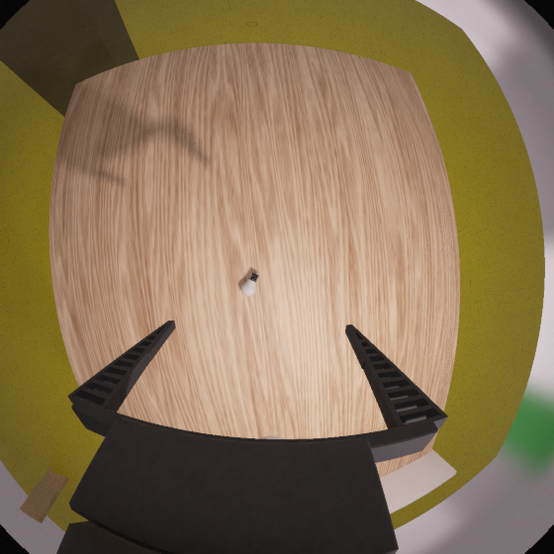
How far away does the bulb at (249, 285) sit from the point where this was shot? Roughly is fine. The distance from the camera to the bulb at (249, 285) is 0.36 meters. 0.36 meters.
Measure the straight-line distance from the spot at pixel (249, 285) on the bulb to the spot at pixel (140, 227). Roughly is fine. I get 0.22 meters.
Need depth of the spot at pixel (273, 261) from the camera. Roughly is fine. The camera is 0.38 meters from the spot at pixel (273, 261).
